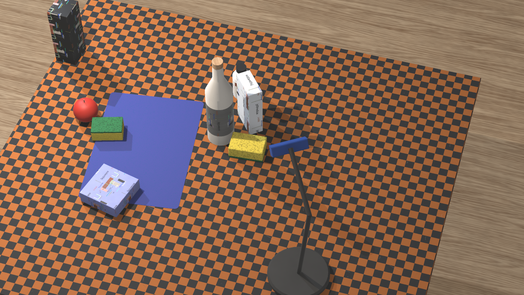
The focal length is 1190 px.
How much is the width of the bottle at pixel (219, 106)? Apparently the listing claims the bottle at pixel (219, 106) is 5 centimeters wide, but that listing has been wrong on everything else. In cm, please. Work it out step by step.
Distance from the camera ≈ 322.1 cm
Opposite edges: (205, 102), (233, 100)
Size in pixels = √((233 − 205)² + (102 − 100)²) = 28 px
Real size = distance from the camera × size in pixels / focal length = 322.1 × 28 / 1190 = 7.6 cm
